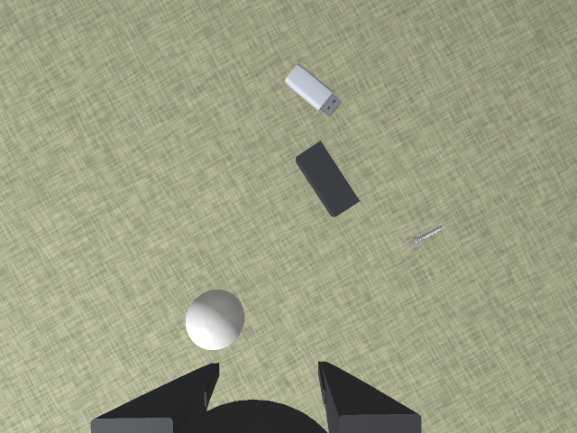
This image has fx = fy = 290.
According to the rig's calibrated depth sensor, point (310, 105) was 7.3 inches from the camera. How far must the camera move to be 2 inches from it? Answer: It works out to 5.3 inches.
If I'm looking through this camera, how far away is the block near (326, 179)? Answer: The camera is 6.6 inches from the block near (326, 179).
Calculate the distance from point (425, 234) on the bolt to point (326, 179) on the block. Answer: Straight line: 2.9 inches.
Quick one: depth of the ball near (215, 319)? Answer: It's 6.1 inches away.
